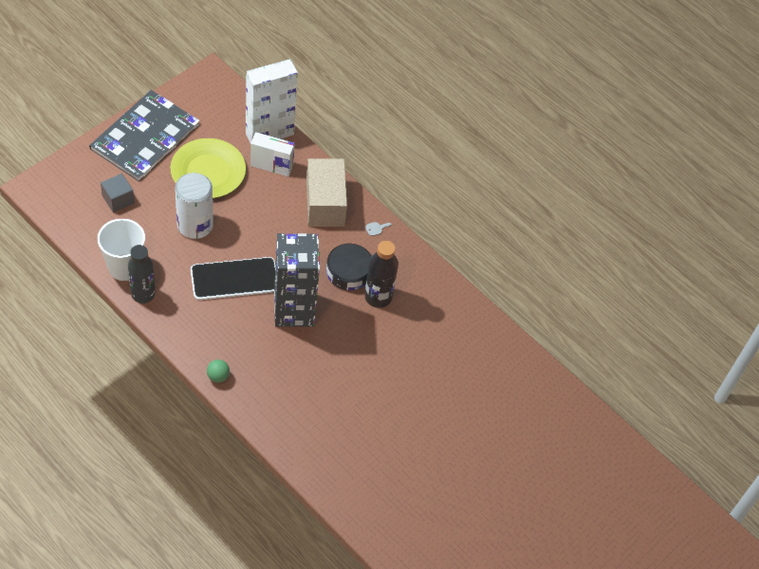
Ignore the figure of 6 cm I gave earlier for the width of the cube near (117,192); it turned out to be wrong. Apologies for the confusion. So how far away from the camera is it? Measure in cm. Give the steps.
Real span ≈ 5.3 cm
Edge pixels: (103, 199), (130, 187)
Span in pixels = √((130 - 103)² + (199 - 187)²) = 30 px
Focal length ≈ 1410 px
Distance from the camera = focal length × real span / span in pixels = 1410 × 5.3 / 30 = 249.1 cm
